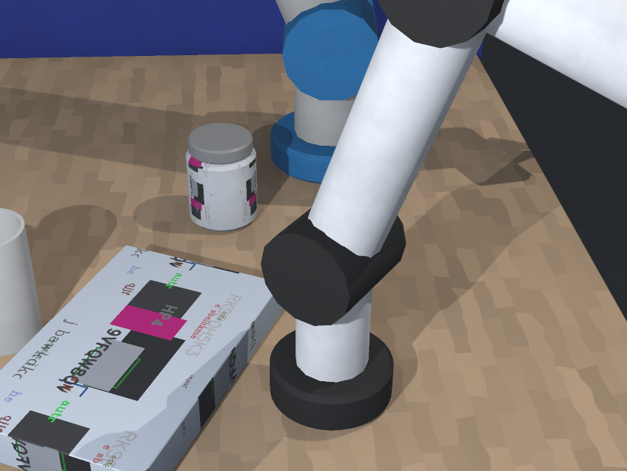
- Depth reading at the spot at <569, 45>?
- about 0.53 m
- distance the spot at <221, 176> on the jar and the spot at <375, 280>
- about 0.29 m
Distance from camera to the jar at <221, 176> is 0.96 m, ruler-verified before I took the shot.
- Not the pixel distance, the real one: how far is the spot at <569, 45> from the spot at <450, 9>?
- about 0.07 m
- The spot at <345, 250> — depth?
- about 0.68 m
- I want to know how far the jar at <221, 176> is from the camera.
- 0.96 m
